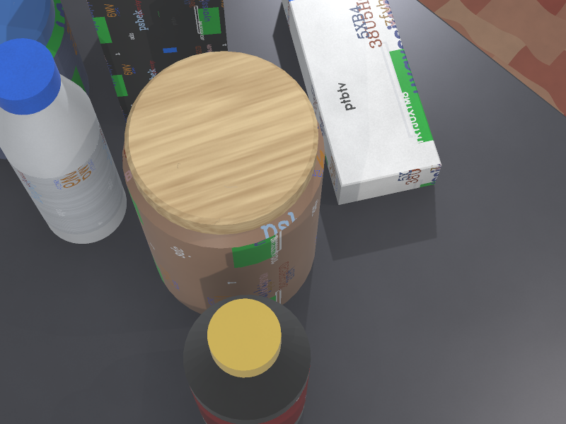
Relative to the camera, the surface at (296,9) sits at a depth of 56 centimeters.
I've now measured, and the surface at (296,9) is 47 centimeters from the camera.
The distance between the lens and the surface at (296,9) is 47 centimeters.
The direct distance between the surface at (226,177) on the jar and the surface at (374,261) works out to 13.3 centimeters.
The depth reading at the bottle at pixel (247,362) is 32.3 centimeters.
